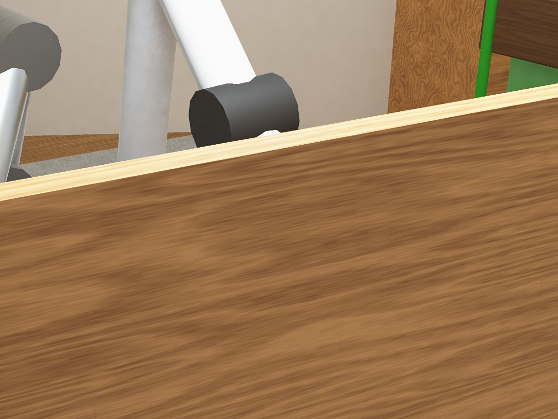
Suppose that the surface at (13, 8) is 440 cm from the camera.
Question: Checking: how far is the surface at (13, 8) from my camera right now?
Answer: 440 cm

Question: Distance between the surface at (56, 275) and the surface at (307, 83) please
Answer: 408.9 cm

